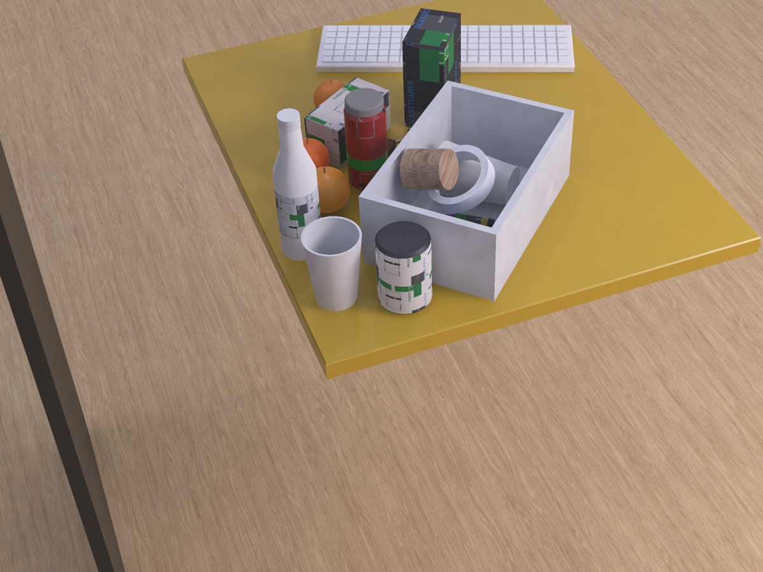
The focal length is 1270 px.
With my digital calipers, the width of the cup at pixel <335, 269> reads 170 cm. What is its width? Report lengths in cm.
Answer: 170 cm can't be right. It looks like about 7 cm.
